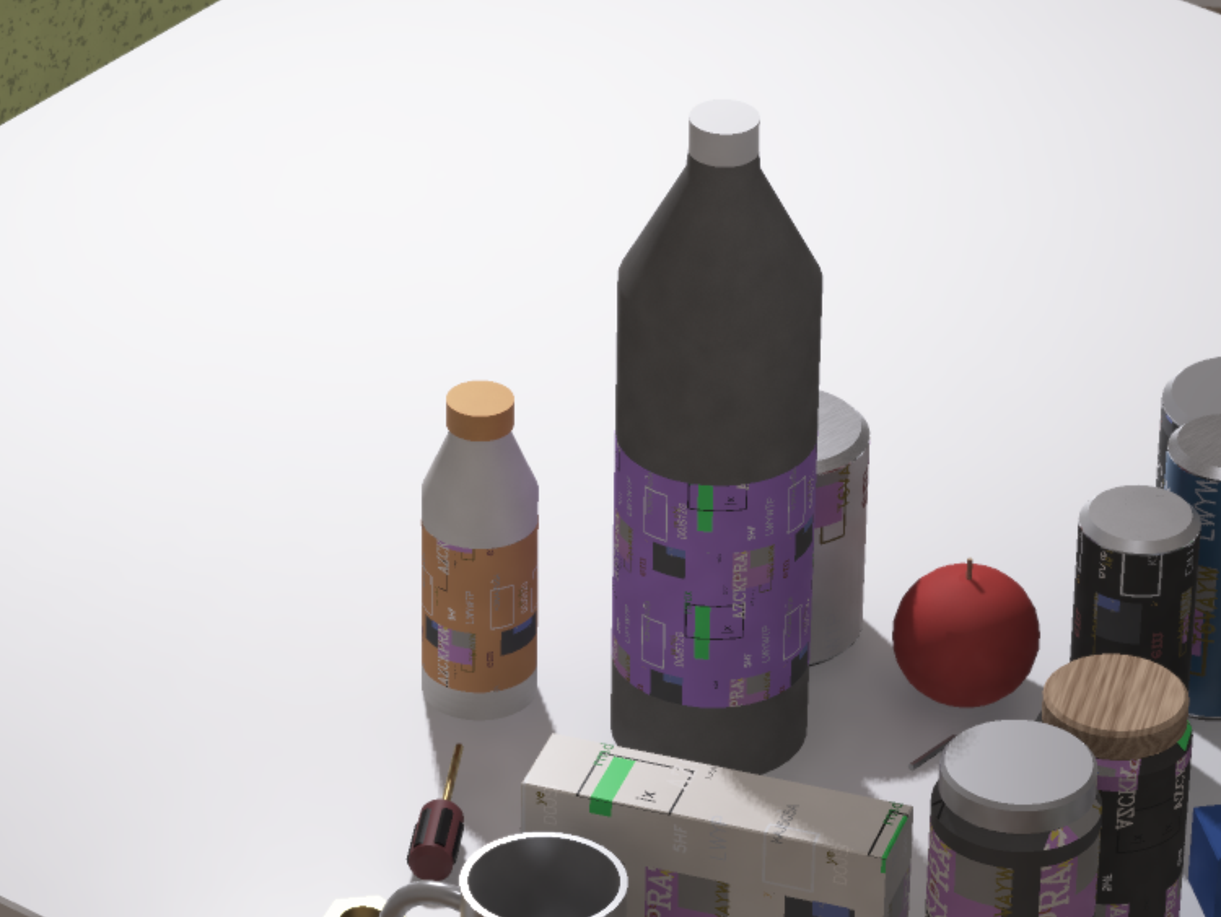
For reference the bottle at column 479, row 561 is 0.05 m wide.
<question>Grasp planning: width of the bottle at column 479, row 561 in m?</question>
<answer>0.05 m.</answer>
